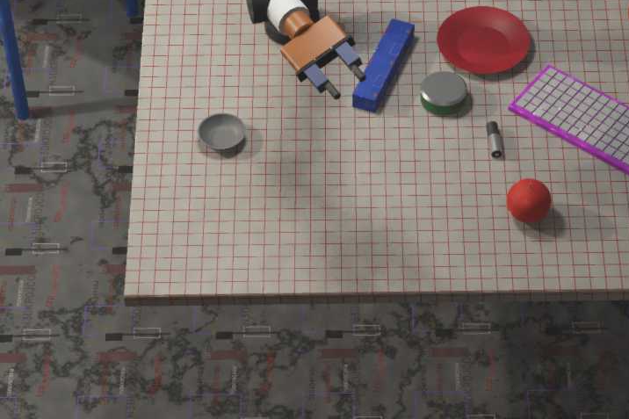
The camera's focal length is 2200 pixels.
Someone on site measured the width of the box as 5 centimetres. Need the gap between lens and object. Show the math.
Actual size ≈ 5.0 cm (from the question)
Endpoints: (371, 59), (396, 72)
Size in pixels = √((396 − 371)² + (72 − 59)²) = 28 px
Distance = focal length × actual size ÷ size in pixels = 2200 × 5.0 ÷ 28 = 392.9 cm
